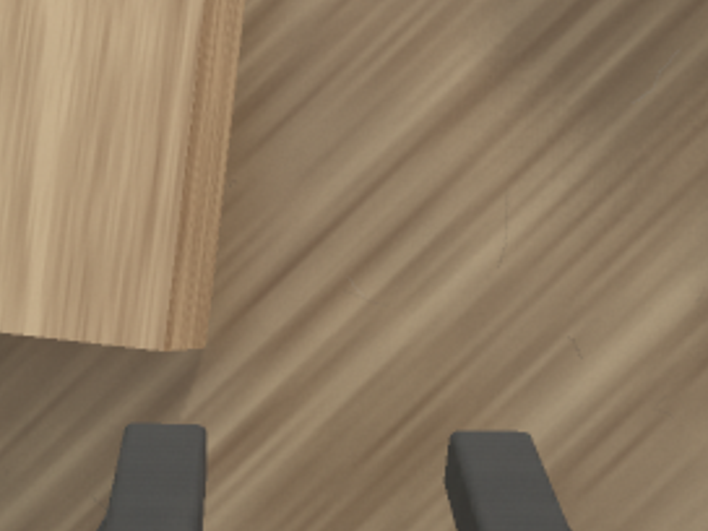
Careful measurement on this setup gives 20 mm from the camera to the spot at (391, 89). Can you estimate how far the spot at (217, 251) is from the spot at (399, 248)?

4cm

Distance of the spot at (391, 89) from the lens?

That 20 mm doesn't fit this picture. I'd estimate 20cm.

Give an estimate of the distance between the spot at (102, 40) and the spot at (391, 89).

6cm

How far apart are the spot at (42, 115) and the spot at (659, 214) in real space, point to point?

12cm

